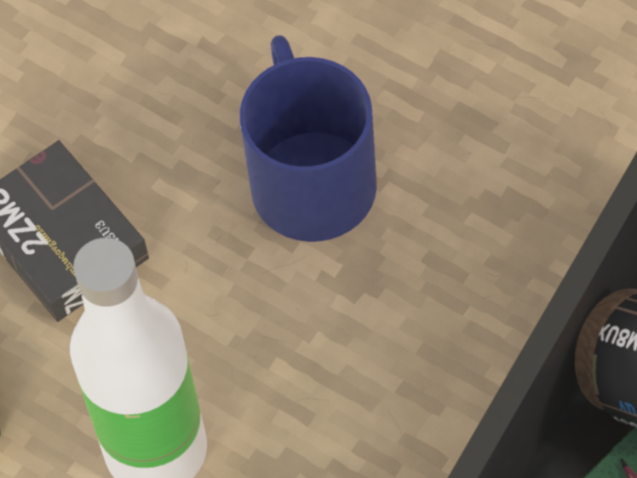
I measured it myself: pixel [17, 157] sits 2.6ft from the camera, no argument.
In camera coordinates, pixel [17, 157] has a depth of 2.6ft.
